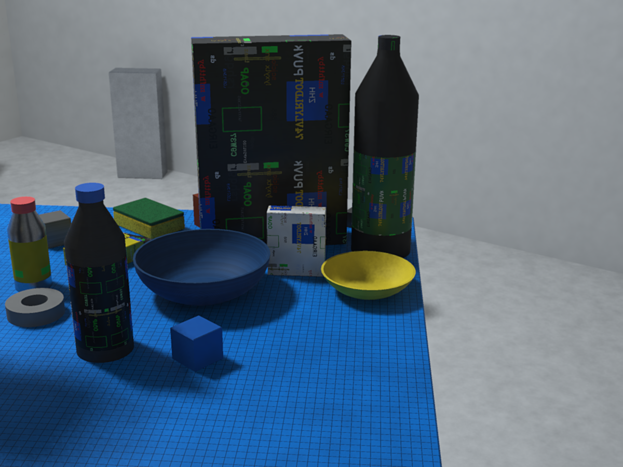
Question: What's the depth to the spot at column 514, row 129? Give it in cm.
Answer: Around 329.9 centimetres

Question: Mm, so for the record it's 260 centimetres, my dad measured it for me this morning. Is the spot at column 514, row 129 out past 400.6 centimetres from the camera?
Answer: No

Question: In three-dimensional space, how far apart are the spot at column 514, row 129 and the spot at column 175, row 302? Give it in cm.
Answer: Around 198.2 centimetres

